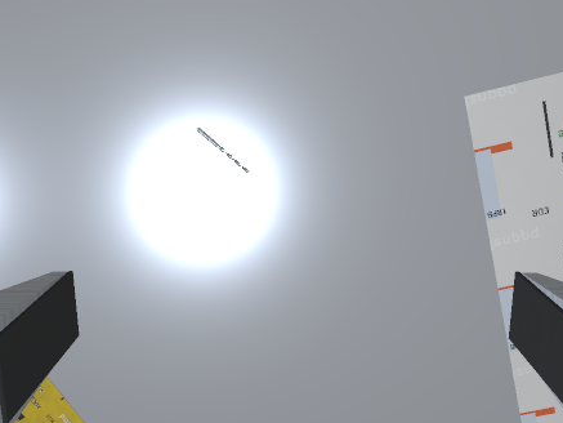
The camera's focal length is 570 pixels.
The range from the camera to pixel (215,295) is 45.2 cm.
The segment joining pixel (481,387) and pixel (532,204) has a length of 15.3 cm.
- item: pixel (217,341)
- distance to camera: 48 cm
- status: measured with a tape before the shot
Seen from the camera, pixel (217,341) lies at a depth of 48 cm.
